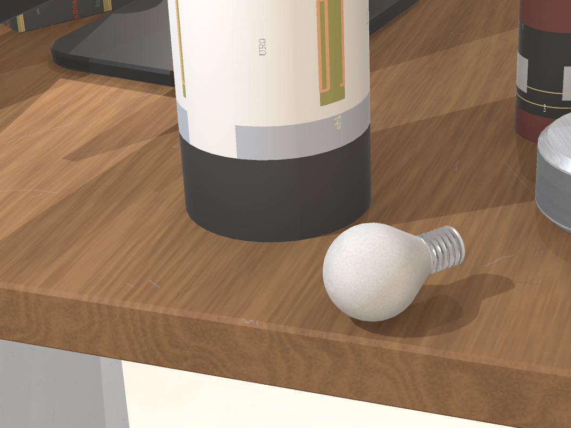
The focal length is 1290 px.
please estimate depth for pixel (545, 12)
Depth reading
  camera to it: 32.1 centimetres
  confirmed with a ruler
32.1 centimetres.

